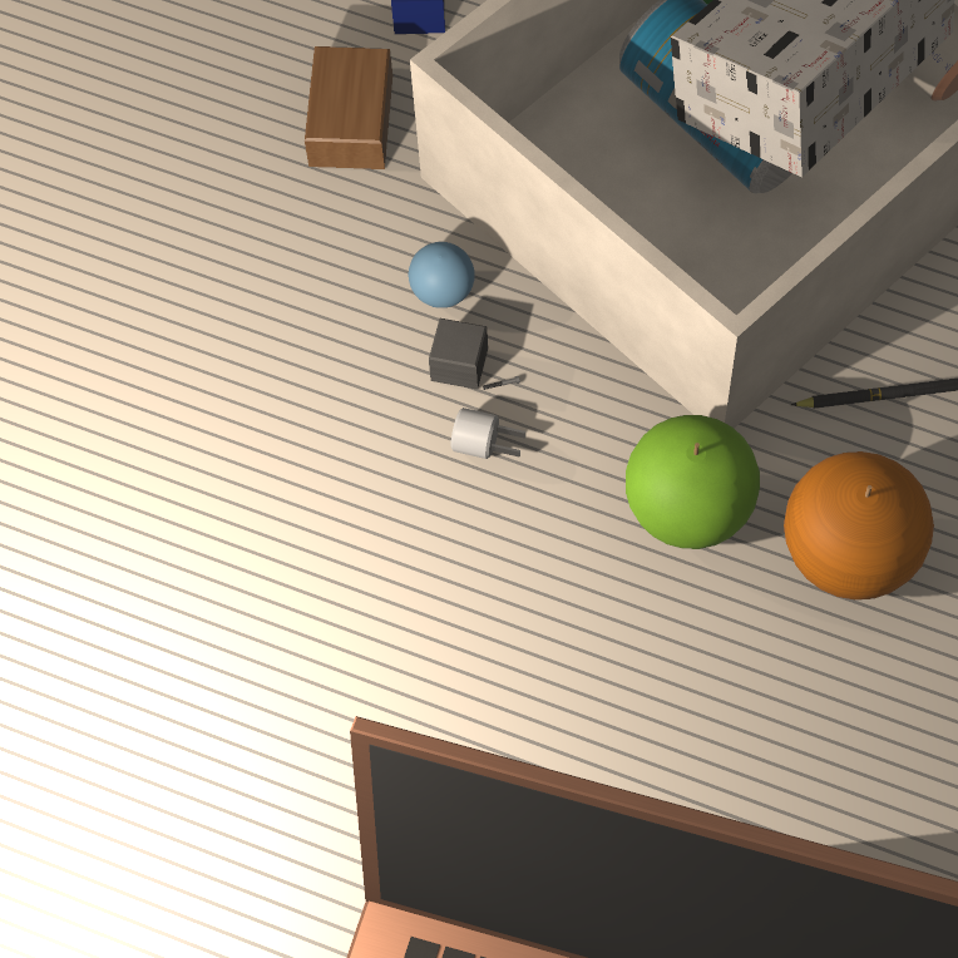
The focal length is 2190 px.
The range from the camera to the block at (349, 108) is 1.36 m.
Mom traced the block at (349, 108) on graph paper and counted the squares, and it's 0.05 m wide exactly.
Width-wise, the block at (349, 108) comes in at 0.05 m.
